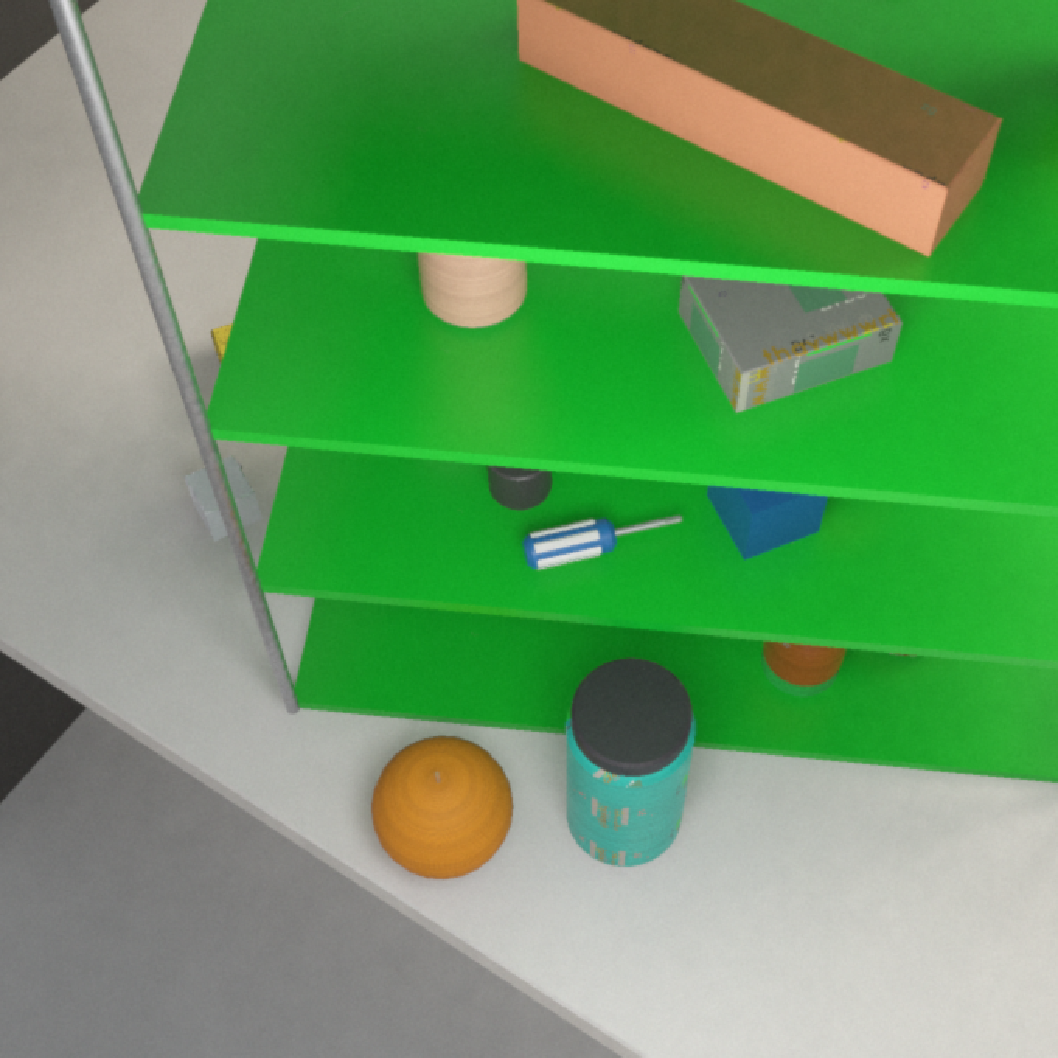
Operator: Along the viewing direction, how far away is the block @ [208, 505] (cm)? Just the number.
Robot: 106.4
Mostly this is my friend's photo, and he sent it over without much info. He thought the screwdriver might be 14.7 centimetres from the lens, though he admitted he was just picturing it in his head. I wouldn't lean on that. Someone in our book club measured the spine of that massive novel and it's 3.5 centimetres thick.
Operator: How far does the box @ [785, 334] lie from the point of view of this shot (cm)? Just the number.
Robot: 76.6
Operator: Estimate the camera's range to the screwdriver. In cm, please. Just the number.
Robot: 88.9
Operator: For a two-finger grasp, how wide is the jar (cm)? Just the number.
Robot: 6.8
